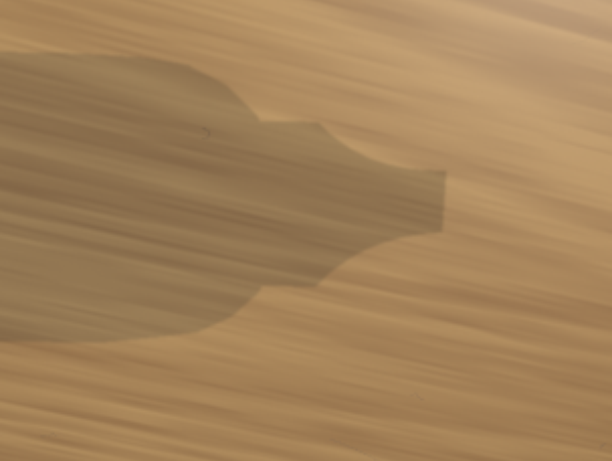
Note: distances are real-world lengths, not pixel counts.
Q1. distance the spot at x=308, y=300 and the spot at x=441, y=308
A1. 3 centimeters

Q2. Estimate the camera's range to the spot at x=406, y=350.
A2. 20 centimeters from the camera.

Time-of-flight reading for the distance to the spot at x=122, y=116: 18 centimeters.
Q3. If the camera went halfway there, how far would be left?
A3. Going by the figure you gave, it's 9 centimeters.

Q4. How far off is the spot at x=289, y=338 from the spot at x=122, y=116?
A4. It comes to 6 centimeters.

